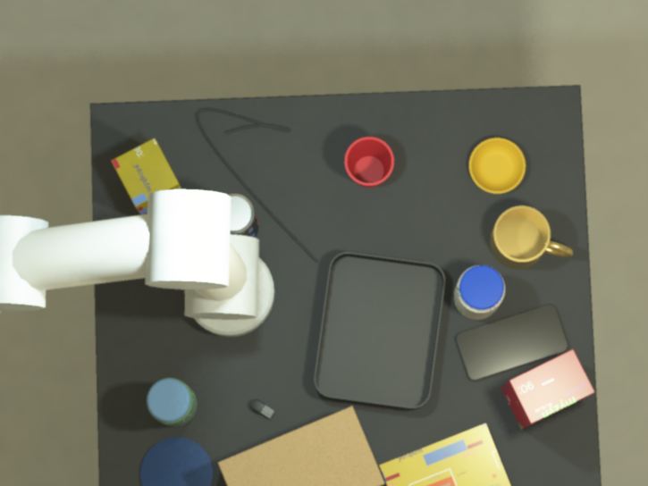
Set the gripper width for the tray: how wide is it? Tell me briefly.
It's about 0.16 m across.
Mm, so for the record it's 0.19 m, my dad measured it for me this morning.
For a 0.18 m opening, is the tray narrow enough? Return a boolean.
false
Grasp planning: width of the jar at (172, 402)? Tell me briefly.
0.08 m wide.
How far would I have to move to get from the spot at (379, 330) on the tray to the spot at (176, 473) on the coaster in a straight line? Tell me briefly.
Straight line: 0.4 m.
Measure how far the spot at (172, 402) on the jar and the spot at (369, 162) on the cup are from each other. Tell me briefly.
Straight line: 0.52 m.
